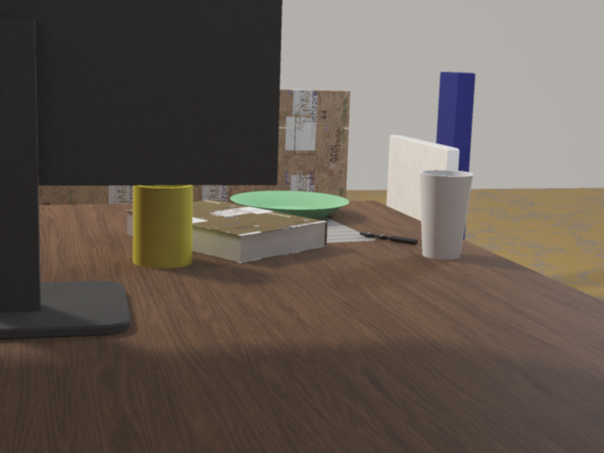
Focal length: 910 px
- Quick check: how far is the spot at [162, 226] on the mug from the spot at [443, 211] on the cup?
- Roughly 36.2 centimeters
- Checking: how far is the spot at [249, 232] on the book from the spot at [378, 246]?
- Roughly 21.1 centimeters
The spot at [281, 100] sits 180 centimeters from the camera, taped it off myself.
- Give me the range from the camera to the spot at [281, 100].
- 180 centimeters
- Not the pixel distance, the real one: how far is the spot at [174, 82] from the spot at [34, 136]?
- Roughly 14.2 centimeters
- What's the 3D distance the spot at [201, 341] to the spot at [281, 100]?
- Roughly 104.5 centimeters
